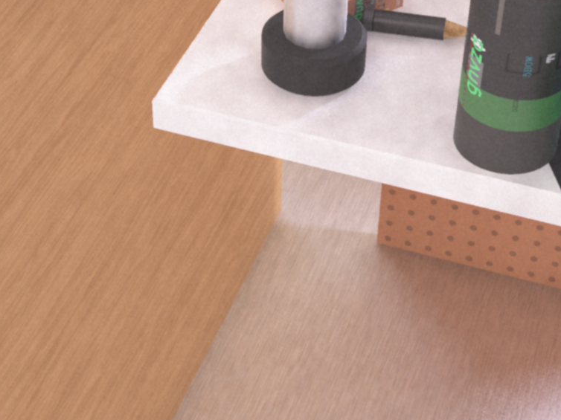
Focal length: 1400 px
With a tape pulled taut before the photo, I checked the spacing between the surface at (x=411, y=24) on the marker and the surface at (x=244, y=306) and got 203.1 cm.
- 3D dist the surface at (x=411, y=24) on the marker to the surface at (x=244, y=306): 203.1 cm.
